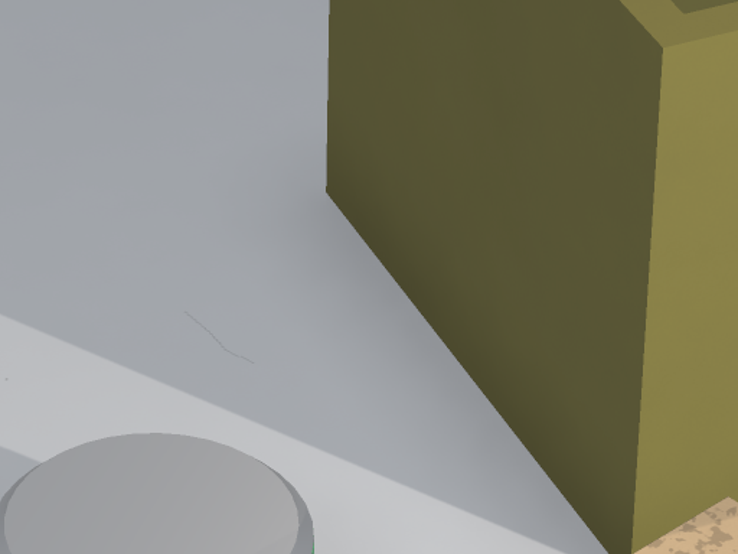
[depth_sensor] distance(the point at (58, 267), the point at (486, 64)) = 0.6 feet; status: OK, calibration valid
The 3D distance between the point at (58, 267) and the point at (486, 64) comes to 0.6 feet.
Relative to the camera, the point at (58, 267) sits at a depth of 5.2 feet.
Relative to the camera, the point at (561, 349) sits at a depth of 4.9 feet.
